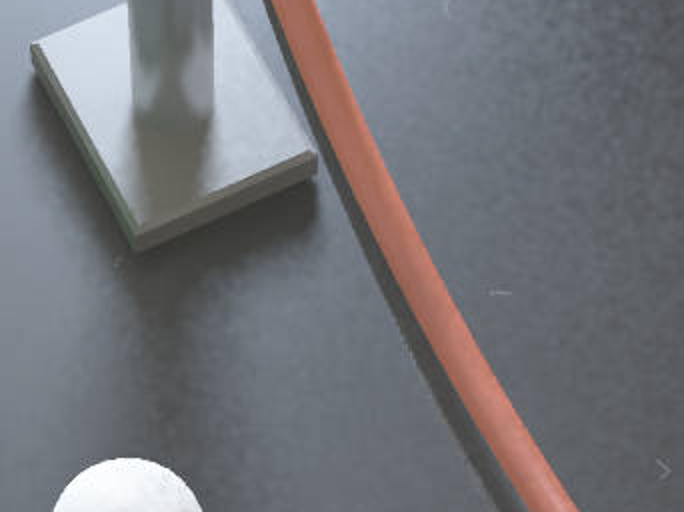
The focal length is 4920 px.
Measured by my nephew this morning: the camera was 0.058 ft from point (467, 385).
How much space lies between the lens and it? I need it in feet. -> Roughly 4 ft. The 0.058 ft figure must have the wrong number or unit.
